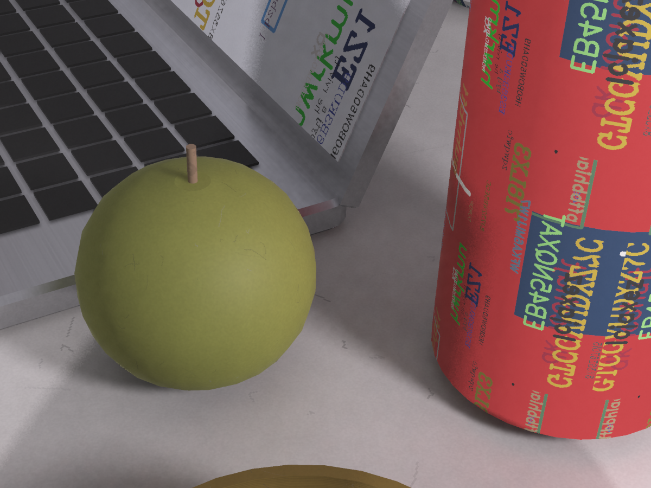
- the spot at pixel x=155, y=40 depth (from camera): 443 mm
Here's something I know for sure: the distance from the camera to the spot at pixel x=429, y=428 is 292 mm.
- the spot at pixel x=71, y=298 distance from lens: 322 mm
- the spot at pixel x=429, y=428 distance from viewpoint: 292 mm
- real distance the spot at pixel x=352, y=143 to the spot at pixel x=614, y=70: 142 mm
